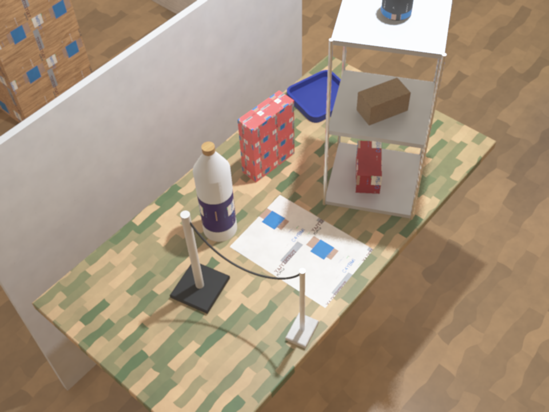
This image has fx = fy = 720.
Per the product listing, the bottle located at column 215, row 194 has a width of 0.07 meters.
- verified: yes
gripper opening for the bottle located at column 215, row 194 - 0.07 meters.
